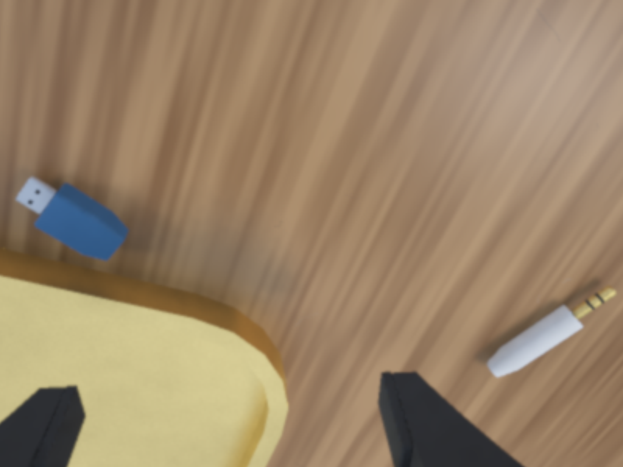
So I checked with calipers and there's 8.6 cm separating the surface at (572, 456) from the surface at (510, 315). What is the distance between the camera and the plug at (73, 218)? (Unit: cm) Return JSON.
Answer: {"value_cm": 12.7}
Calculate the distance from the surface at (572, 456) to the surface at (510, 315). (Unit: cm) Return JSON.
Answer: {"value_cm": 8.6}
